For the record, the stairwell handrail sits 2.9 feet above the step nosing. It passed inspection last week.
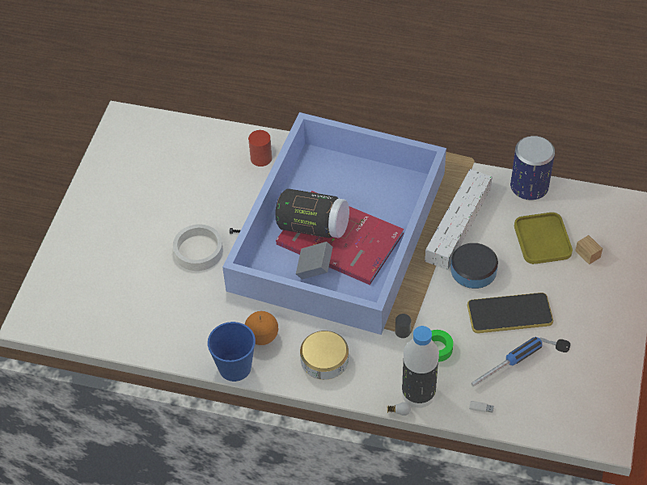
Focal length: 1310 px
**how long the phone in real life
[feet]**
~0.5 feet

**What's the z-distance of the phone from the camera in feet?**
~7.7 feet

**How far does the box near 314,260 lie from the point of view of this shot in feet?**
~7.8 feet

